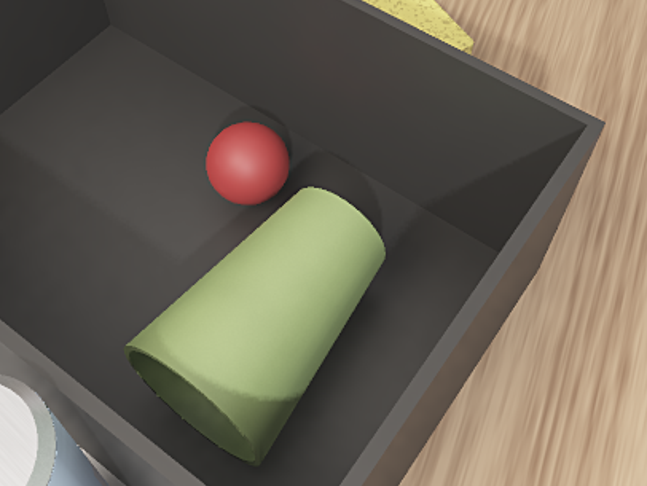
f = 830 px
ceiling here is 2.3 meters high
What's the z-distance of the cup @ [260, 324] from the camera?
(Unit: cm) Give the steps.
Real size ≈ 5.9 cm
Edges: (218, 264), (320, 365)
Apparent size = √((320 - 218)² + (365 - 264)²) = 144 px
Distance = focal length · real size / apparent size = 830 · 5.9 / 144 = 34.0 cm
